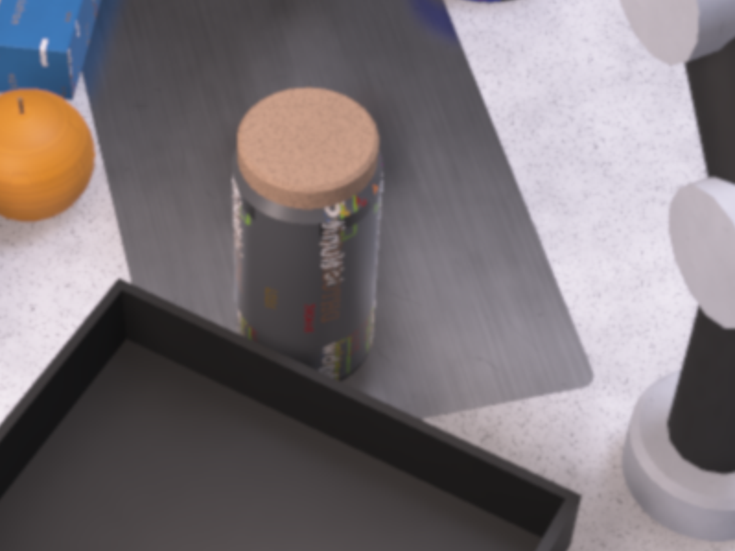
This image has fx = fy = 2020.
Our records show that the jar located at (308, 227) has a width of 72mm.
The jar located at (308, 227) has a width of 72mm.
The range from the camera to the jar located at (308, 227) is 977mm.
